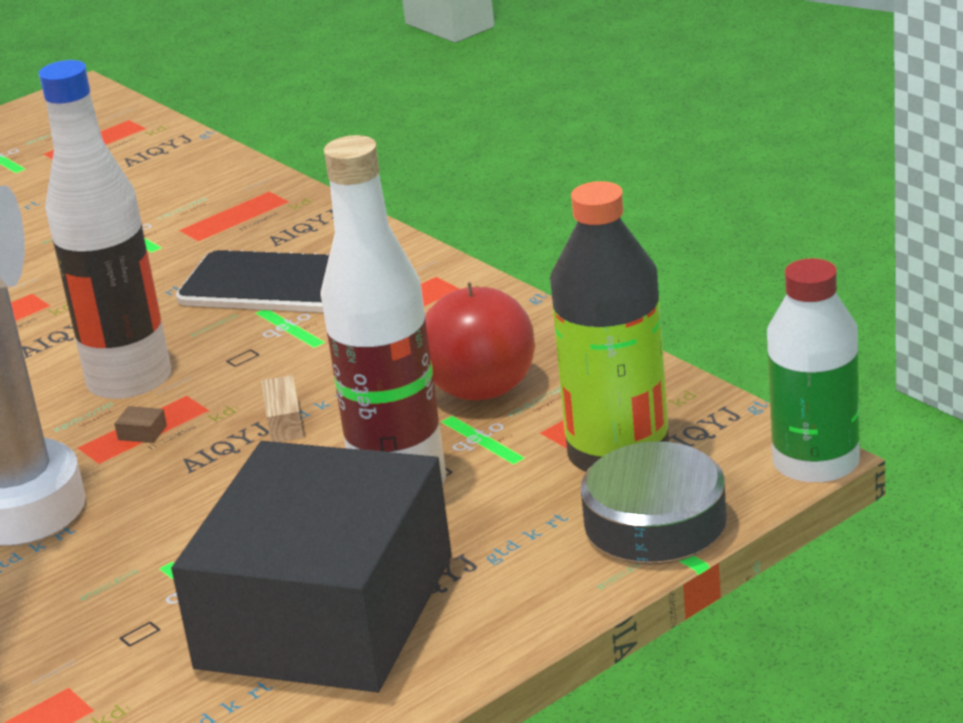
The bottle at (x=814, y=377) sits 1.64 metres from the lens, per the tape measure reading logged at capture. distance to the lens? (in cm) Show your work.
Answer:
Distance = 164.0 cm (as stated)
No estimate is needed, so the answer is 164.0 cm.
